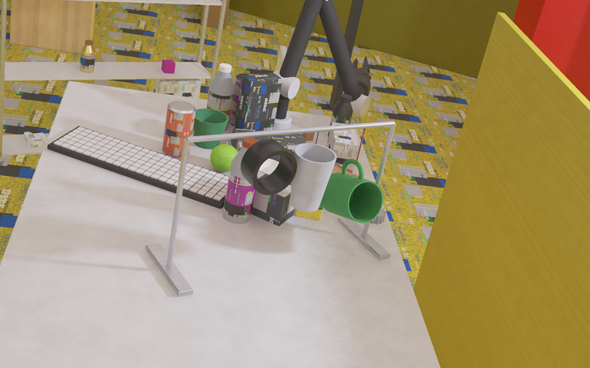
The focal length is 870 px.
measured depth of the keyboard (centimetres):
196
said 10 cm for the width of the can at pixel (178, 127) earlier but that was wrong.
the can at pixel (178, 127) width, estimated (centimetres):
6
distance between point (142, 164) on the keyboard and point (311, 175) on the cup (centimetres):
51
